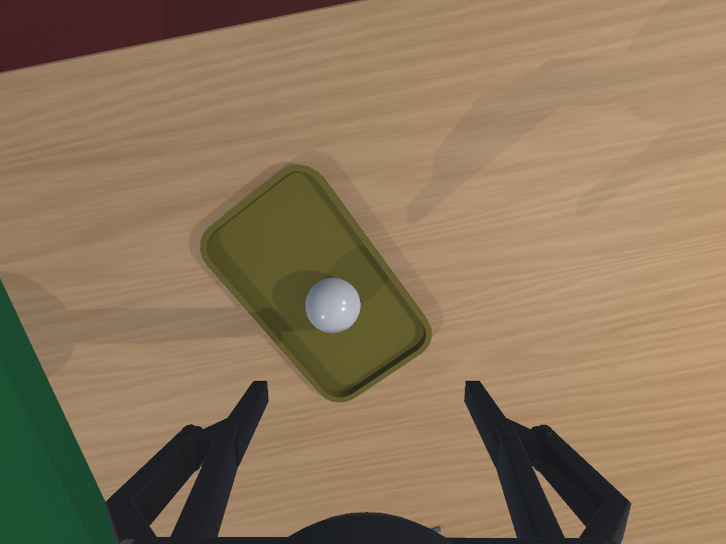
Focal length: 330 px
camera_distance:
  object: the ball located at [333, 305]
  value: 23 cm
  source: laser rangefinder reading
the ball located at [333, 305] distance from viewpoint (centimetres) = 23
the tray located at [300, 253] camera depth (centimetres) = 26
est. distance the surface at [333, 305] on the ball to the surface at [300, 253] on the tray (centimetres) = 6
